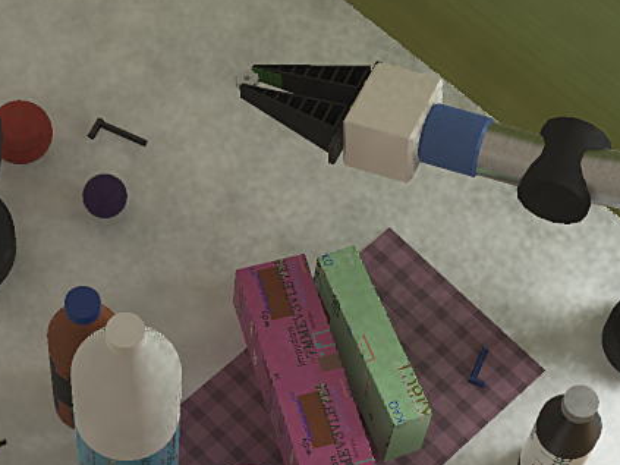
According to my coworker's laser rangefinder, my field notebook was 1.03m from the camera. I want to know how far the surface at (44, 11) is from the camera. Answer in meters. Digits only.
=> 1.98
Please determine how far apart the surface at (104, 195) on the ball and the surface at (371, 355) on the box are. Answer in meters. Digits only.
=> 0.31
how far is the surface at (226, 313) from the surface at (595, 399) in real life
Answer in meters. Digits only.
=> 0.38
